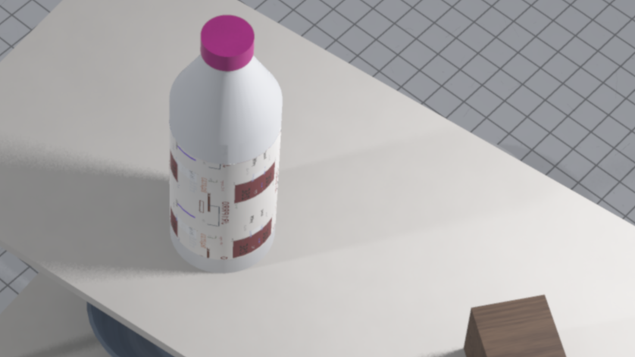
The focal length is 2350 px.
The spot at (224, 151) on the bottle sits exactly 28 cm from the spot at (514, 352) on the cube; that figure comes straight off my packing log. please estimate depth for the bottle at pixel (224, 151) roughly 182 cm
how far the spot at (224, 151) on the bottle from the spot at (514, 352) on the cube 28 cm
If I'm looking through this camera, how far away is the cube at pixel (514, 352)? roughly 186 cm
